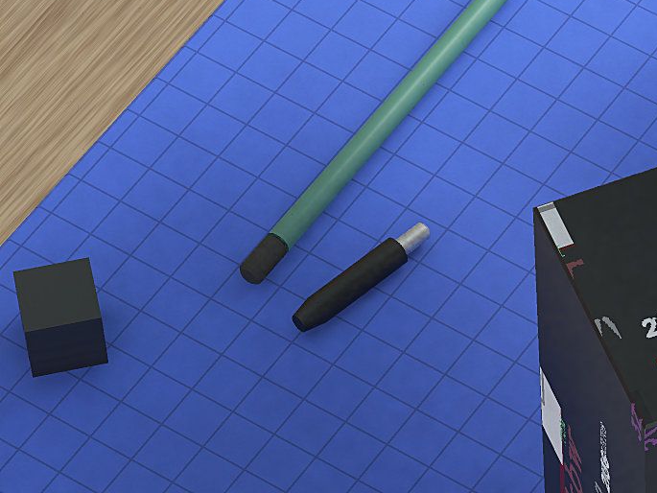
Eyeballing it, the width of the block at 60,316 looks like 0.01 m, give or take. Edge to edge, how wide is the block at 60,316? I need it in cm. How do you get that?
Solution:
Distance ~ 143.1 cm
Edge pixels: (22, 324), (99, 309)
Size in pixels = sqrt((99 - 22)**2 + (324 - 309)**2) = 78 px
Focal length ~ 5120 px
Physical size = distance * size in pixels / focal length = 143.1 * 78 / 5120 = 2.2 cm
